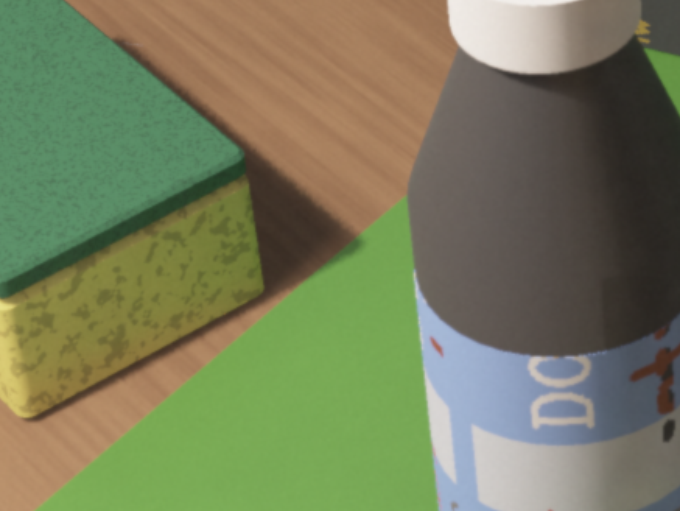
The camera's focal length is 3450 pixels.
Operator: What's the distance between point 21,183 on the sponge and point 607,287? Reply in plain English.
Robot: Around 0.179 m.
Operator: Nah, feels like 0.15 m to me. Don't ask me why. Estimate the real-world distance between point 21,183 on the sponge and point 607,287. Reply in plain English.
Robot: Straight line: 0.179 m.
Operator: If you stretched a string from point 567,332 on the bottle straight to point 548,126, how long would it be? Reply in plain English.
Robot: The distance is about 0.036 m.
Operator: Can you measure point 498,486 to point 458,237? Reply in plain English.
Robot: I'd say 0.052 m.
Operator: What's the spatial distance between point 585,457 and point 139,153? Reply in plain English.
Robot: Just about 0.157 m.
